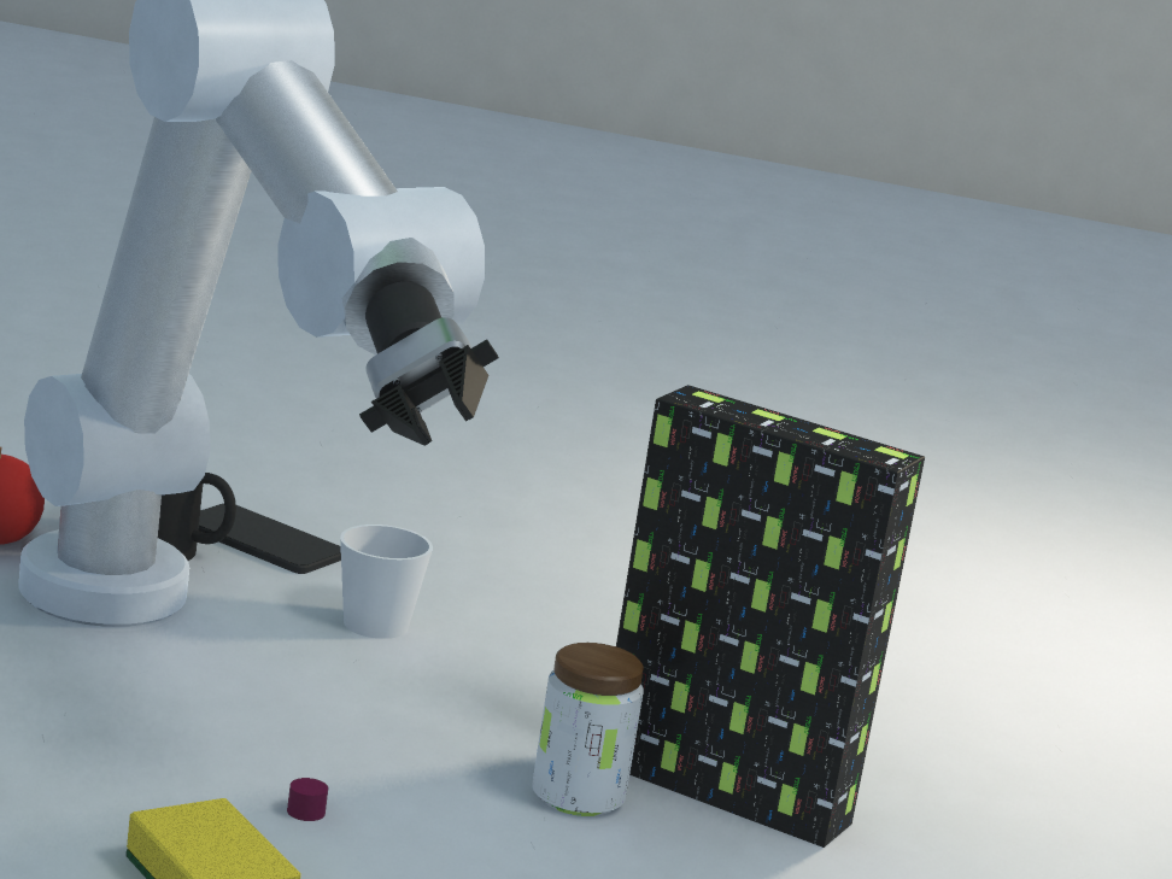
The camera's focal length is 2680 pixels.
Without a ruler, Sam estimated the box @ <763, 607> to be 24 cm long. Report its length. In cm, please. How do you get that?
Depth ≈ 200.0 cm
Edges: (715, 806), (792, 416)
Apparent size = √((792 − 715)² + (806 − 416)²) = 398 px
Real size = depth × apparent size / focal length = 200.0 × 398 / 2680 = 29.7 cm
